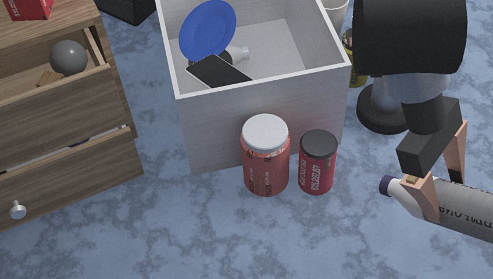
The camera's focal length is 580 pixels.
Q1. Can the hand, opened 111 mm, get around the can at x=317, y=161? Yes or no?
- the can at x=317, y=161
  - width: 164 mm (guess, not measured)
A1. yes

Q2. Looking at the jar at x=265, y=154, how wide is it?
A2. 81 mm

